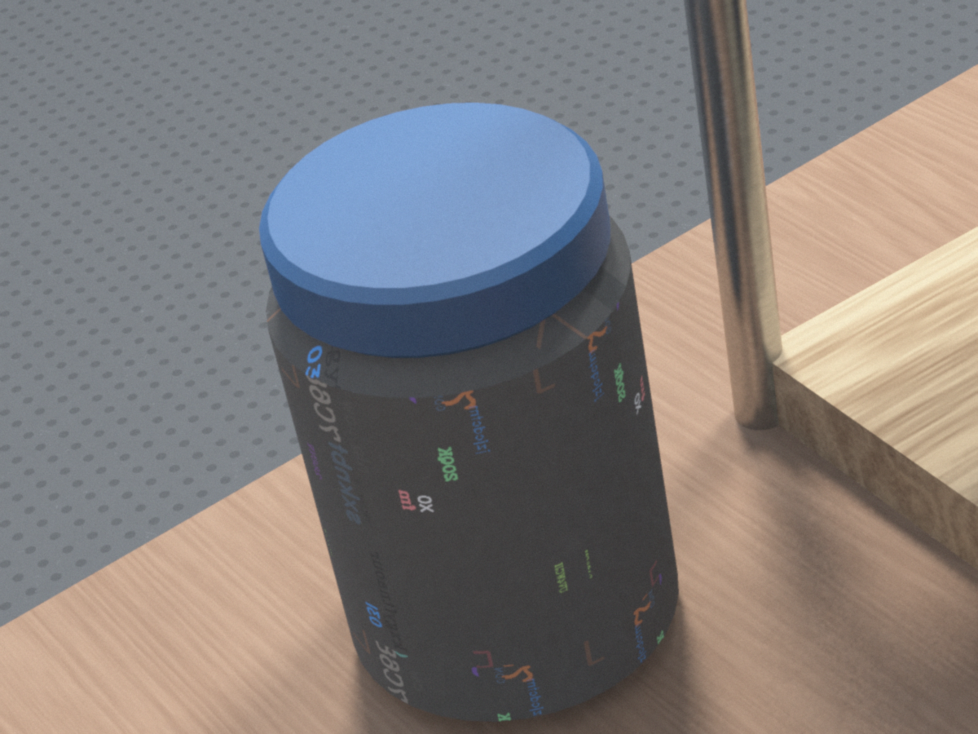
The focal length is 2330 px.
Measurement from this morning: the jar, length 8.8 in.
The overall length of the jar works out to 8.8 in.
